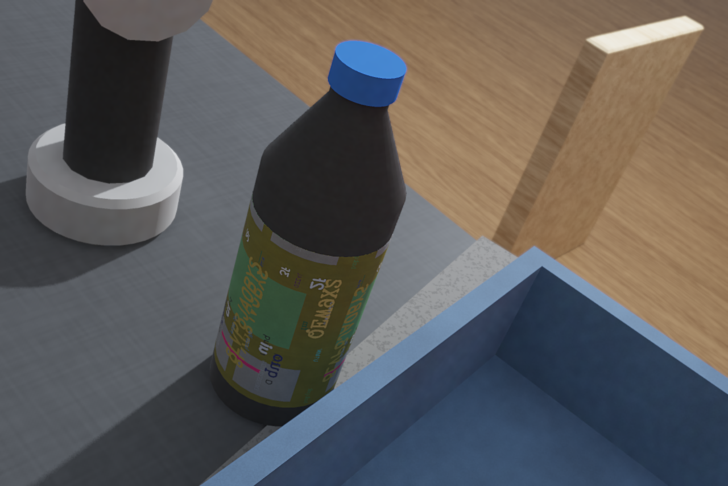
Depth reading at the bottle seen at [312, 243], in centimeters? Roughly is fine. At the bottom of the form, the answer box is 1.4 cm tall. About 37 cm
